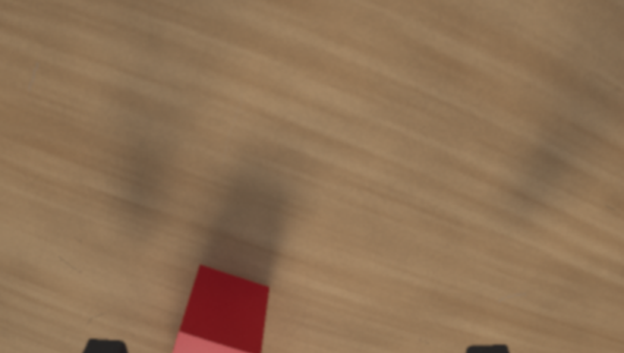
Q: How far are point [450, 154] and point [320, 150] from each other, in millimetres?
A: 27 mm
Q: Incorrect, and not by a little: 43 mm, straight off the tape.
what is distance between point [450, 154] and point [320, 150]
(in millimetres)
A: 43 mm
